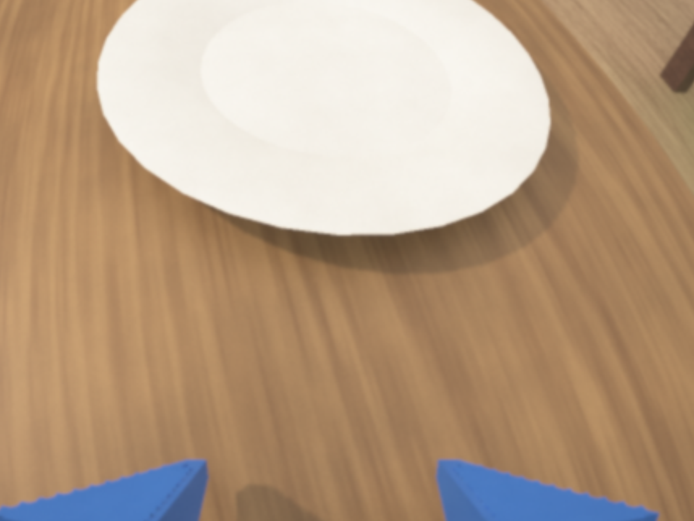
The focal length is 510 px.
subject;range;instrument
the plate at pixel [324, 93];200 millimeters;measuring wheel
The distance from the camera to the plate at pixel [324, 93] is 200 millimeters.
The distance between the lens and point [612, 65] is 1874 millimeters.
